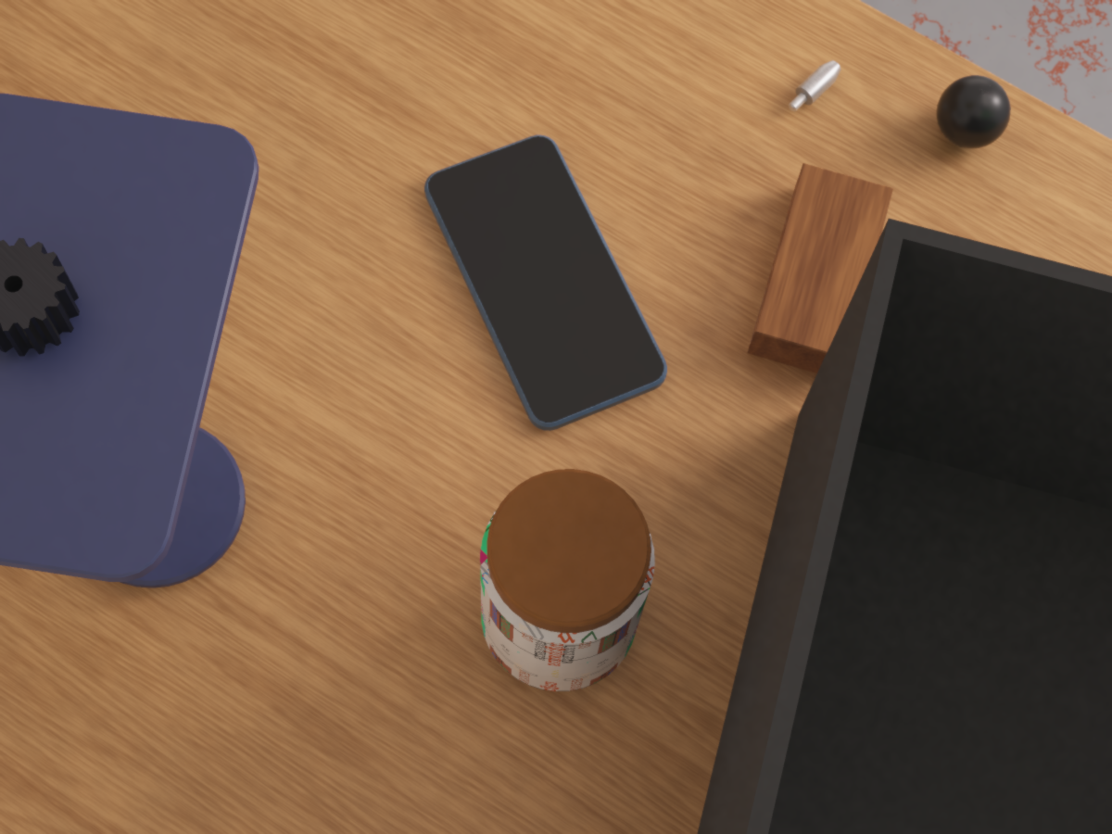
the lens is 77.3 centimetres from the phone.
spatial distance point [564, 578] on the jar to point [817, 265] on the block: 21.7 centimetres
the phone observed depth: 77.3 centimetres
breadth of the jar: 6.3 centimetres
